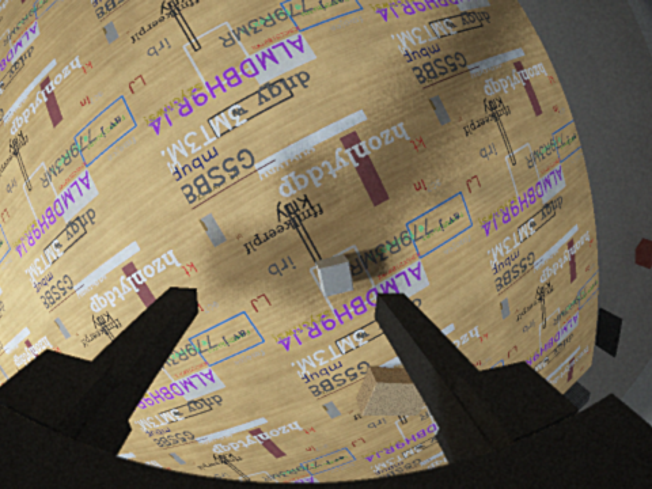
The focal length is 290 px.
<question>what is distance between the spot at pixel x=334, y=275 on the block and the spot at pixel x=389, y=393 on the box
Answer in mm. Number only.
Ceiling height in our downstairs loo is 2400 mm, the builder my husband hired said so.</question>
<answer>134</answer>
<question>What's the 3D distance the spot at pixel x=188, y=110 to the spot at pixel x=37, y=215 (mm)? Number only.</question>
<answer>197</answer>
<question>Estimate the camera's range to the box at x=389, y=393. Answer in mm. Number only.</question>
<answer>252</answer>
